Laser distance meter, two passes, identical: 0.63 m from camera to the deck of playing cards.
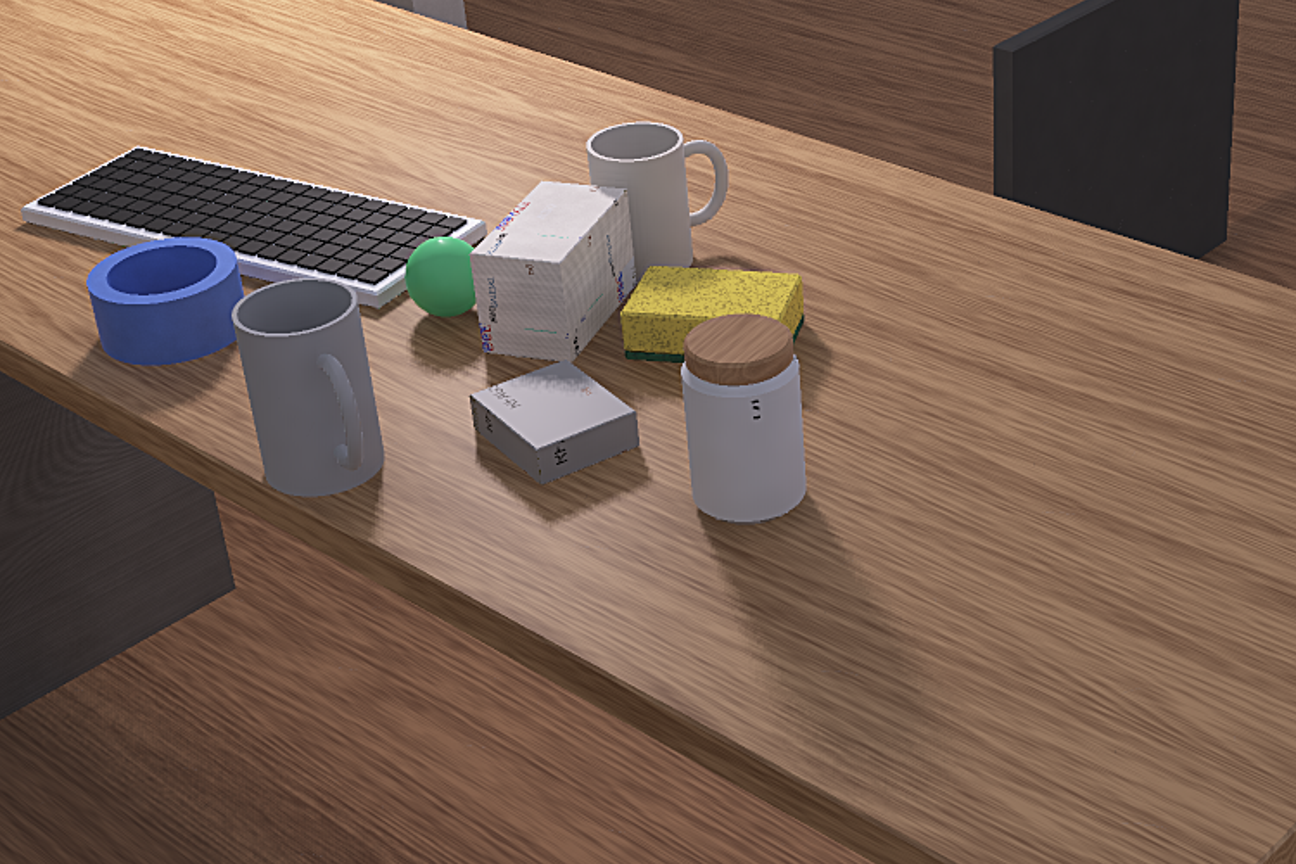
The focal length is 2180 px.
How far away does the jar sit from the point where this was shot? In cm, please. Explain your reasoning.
Physical size ≈ 12.3 cm
Edge pixels: (735, 315), (754, 522)
Size in the image = √((754 - 735)² + (522 - 315)²) = 208 px
Depth = focal length × physical size / size in the image = 2180 × 12.3 / 208 = 128.9 cm
